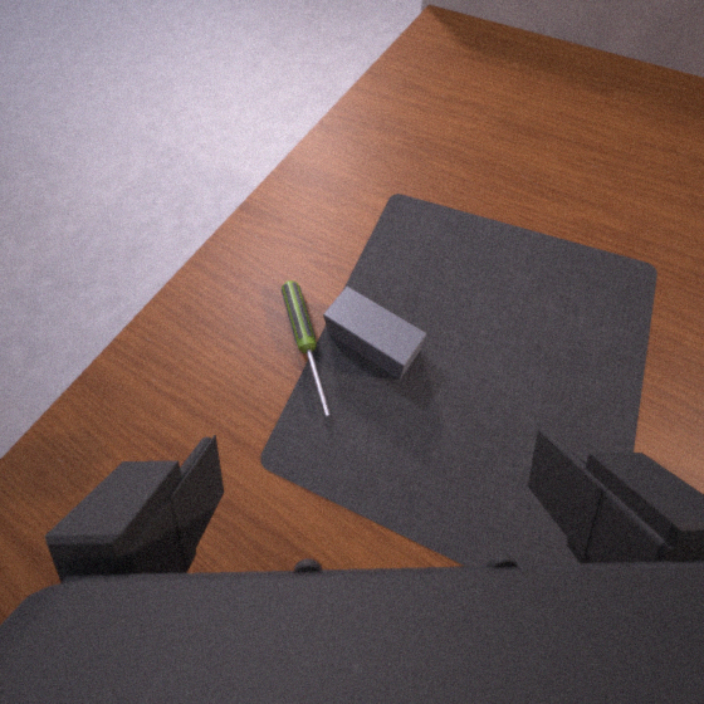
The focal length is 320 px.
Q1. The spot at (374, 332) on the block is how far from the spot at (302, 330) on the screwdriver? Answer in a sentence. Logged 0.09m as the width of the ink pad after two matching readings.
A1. The spot at (302, 330) on the screwdriver and the spot at (374, 332) on the block are 0.067m apart.

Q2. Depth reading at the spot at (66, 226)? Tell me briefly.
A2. The spot at (66, 226) sits 1.394m from the camera.

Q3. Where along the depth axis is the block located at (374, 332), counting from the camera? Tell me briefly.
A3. The camera depth at the block located at (374, 332) is 0.259m.

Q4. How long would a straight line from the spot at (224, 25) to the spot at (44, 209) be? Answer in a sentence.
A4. Taking depth into account, the spot at (224, 25) and the spot at (44, 209) are 1.479m apart.

